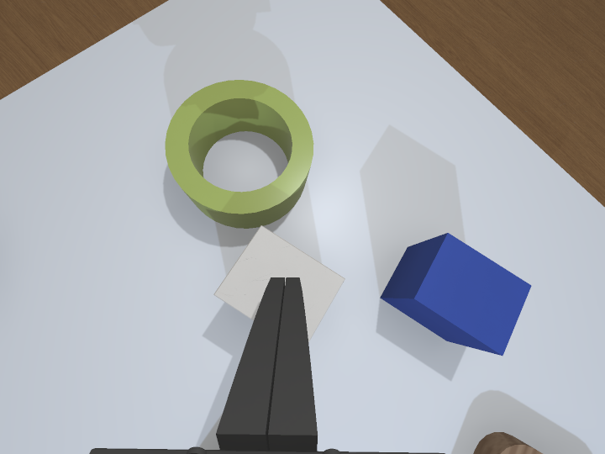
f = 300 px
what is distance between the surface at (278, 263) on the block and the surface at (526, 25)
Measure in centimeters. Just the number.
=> 173.9
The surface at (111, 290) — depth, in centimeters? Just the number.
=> 23.6
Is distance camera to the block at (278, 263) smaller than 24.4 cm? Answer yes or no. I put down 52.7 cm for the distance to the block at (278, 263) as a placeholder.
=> yes
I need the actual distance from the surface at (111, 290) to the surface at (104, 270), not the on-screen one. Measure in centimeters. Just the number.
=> 1.7
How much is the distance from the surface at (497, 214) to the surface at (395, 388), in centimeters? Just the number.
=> 18.4
